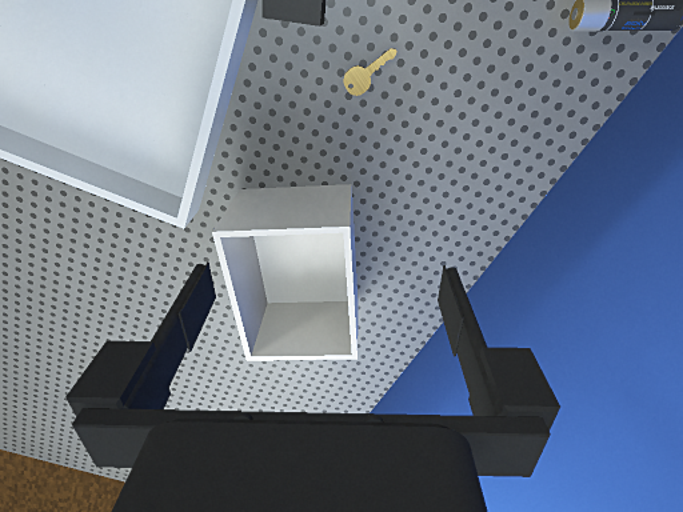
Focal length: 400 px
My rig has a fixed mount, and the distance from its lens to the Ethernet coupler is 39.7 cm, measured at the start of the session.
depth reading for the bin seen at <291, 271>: 41.3 cm
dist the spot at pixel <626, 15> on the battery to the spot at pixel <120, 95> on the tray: 37.9 cm
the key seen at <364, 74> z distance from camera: 31 cm
